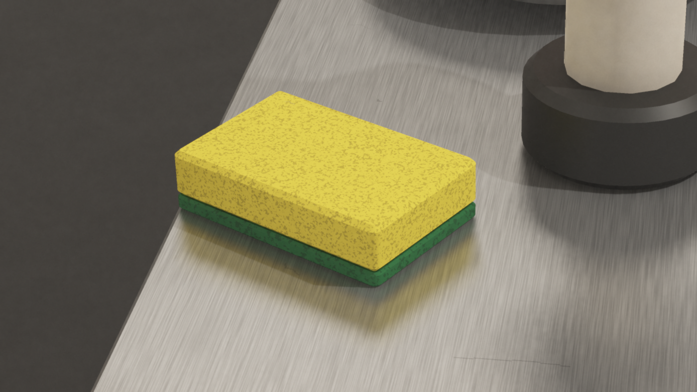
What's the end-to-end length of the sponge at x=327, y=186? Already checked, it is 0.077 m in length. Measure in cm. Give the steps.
Actual size ~ 7.7 cm (as stated)
So the length is 7.7 cm.
